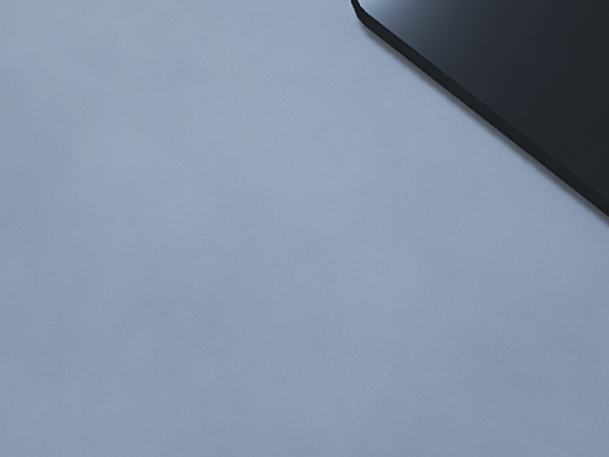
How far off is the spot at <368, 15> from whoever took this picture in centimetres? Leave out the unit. 15.9
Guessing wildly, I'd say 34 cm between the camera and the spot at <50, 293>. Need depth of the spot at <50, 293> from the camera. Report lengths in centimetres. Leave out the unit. 19.4
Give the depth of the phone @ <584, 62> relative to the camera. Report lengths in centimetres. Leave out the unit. 14.6
